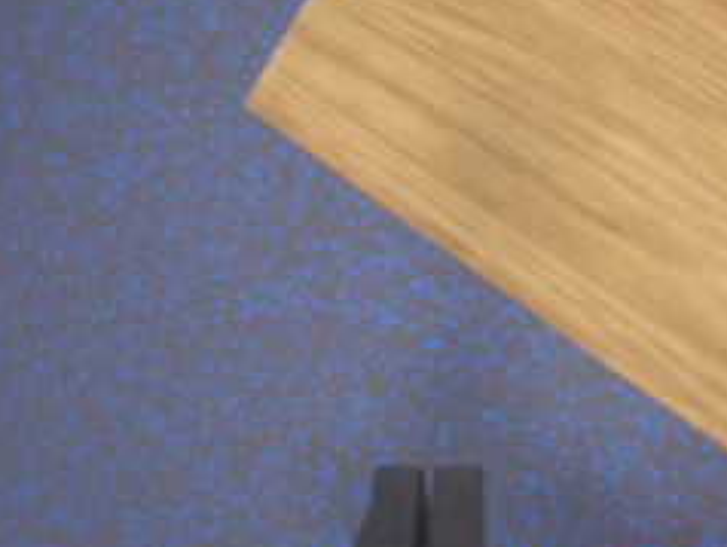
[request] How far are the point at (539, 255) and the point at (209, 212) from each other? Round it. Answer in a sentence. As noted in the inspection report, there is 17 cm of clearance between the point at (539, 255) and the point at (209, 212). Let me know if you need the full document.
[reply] In the real scene, the point at (539, 255) and the point at (209, 212) are separated by 17 cm, point to point.
